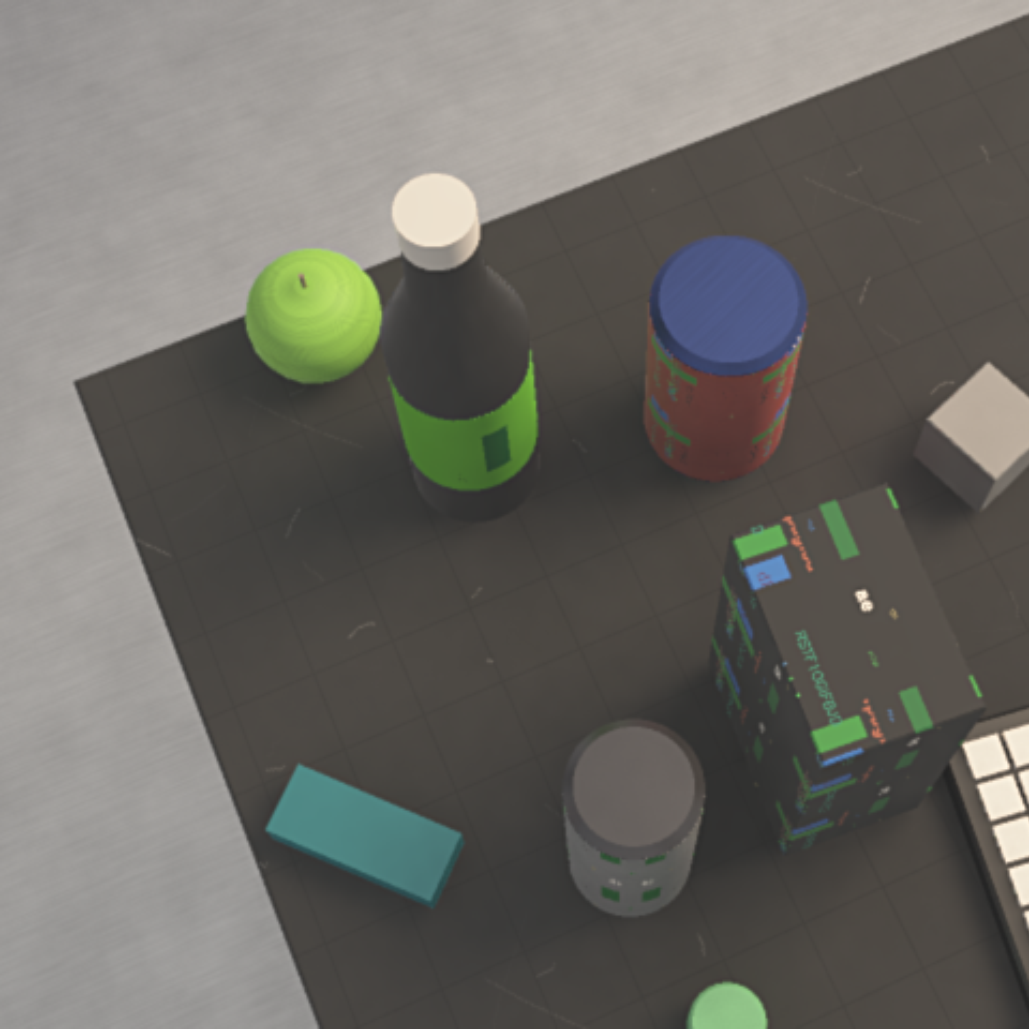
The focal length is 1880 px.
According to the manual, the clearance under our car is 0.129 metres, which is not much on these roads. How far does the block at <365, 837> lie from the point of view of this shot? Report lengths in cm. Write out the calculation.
Physical span ≈ 3.2 cm
Edges: (349, 872), (380, 801)
Span in pixels = √((380 − 349)² + (872 − 801)²) = 77 px
Distance = focal length × physical span / span in pixels = 1880 × 3.2 / 77 = 78.1 cm
